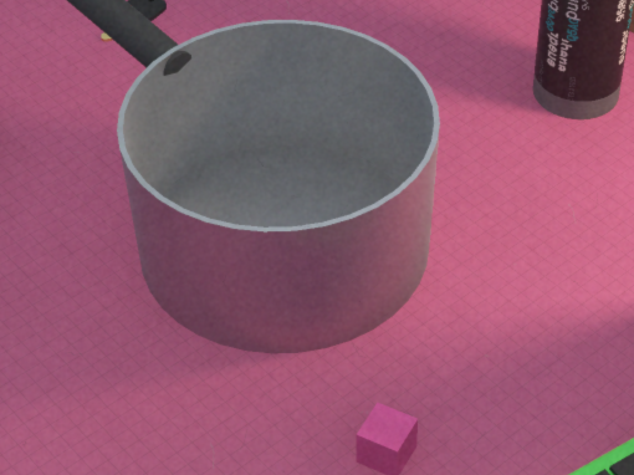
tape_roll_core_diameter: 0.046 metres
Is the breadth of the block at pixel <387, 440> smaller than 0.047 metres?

yes

